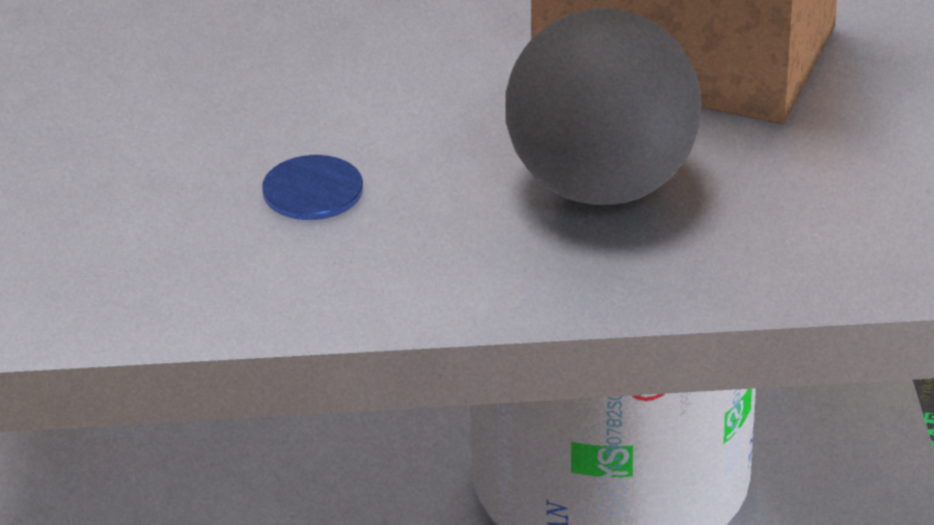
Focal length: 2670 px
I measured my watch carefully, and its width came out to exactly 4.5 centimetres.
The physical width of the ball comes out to 4.2 centimetres.
